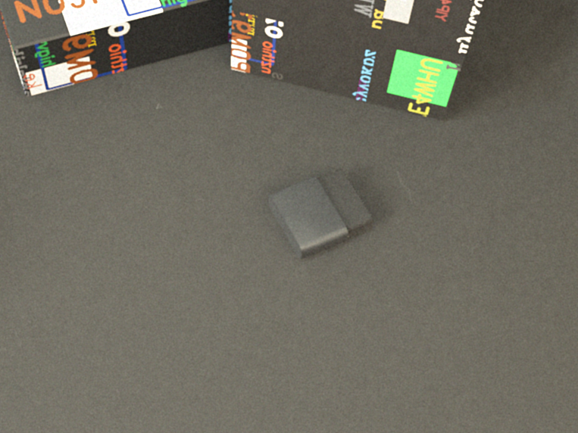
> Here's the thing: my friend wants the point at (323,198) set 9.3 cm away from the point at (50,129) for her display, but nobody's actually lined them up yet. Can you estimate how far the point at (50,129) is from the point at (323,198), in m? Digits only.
0.109
